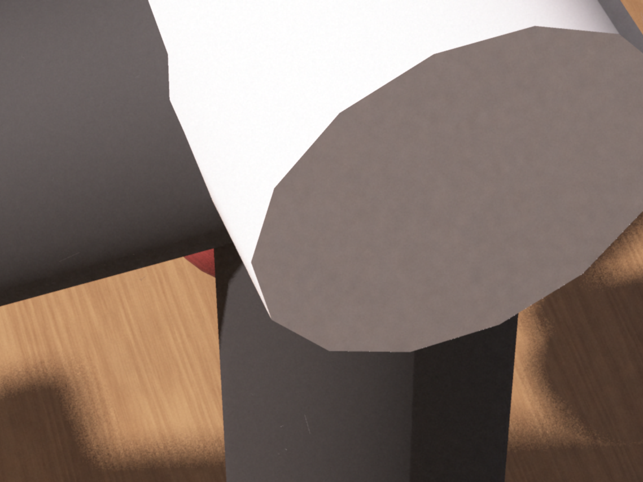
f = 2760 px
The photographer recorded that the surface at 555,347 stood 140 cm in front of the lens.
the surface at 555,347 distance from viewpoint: 140 cm
